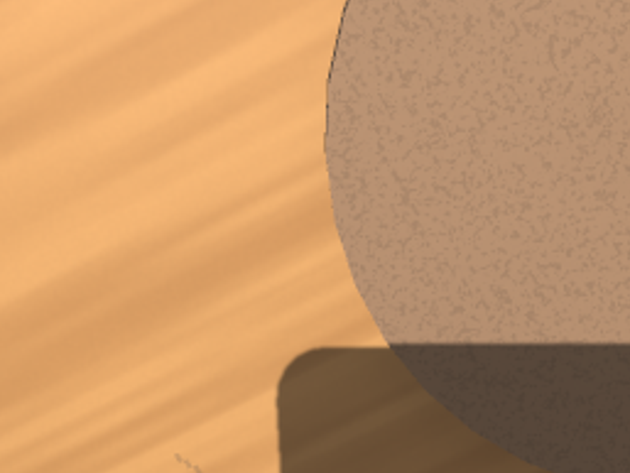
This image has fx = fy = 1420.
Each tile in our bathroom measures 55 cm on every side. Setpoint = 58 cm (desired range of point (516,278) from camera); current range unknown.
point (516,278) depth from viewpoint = 18 cm
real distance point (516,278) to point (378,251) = 2 cm
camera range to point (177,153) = 18 cm
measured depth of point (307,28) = 18 cm
